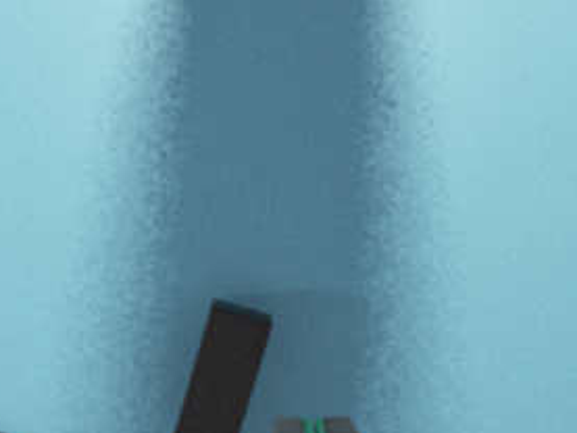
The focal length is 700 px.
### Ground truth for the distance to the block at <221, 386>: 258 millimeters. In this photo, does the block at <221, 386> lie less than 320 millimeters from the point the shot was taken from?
Yes.

